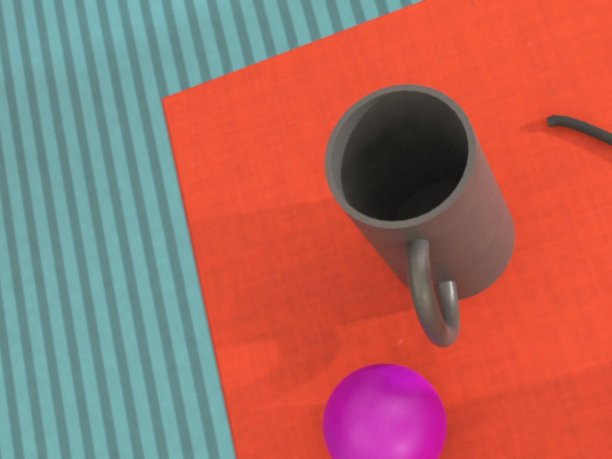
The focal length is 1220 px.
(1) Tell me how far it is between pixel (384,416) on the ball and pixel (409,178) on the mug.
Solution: 12.8 cm.
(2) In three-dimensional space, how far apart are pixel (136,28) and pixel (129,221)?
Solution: 25.3 cm.
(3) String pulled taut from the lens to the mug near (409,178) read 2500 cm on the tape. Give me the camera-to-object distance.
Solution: About 60.1 cm, going by the photo. Is 2500 cm a typo?
